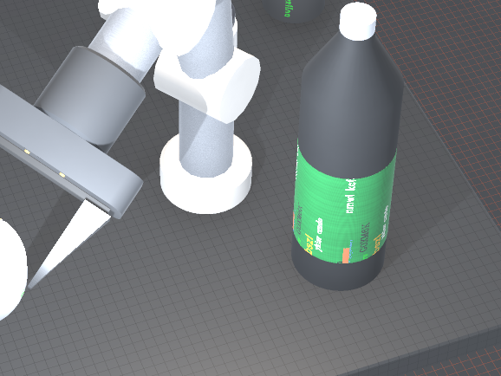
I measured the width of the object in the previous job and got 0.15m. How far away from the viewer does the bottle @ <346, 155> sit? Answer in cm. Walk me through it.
Actual size: about 8.6 cm
Opposite edges: (298, 143), (396, 150)
Size in pixels = sqrt((396 - 298)^2 + (150 - 143)^2) = 98 px
Focal length: about 1940 px
Distance = focal length * actual size / size in pixels = 1940 * 8.6 / 98 = 170.2 cm
